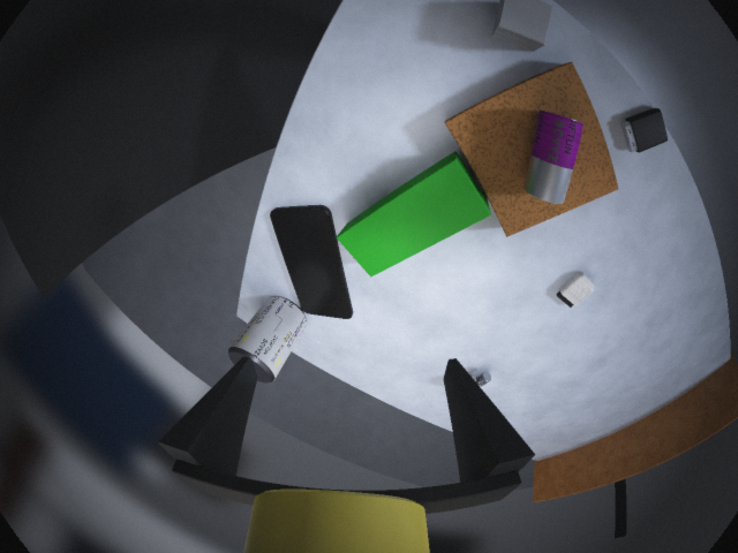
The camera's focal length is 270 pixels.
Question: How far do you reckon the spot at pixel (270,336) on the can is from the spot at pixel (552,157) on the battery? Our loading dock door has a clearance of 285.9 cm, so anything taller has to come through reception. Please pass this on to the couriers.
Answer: My estimate is 34.8 cm.

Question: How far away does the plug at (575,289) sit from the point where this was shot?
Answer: Its depth is about 22.8 cm.

